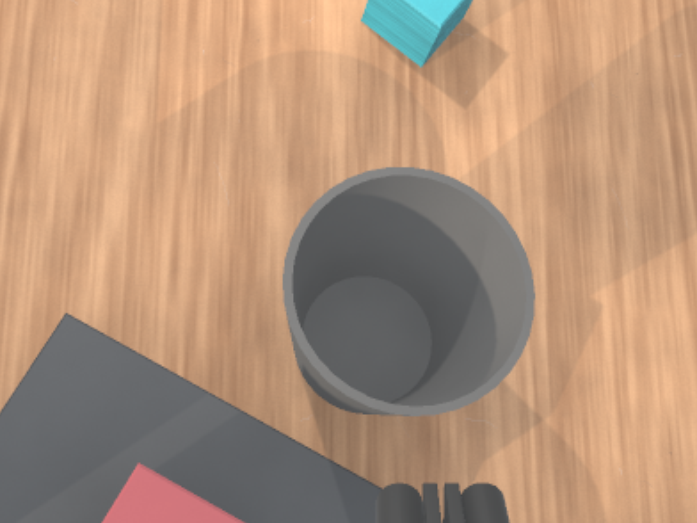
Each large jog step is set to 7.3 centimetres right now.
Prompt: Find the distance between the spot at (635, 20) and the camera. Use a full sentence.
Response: The camera is separated from the spot at (635, 20) by 44.6 centimetres.

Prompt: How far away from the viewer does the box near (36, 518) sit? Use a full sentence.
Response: Seen from the camera, the box near (36, 518) lies at a depth of 31.7 centimetres.

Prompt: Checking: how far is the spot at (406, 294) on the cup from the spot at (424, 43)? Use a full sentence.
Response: The distance from the spot at (406, 294) on the cup to the spot at (424, 43) is 10.6 centimetres.

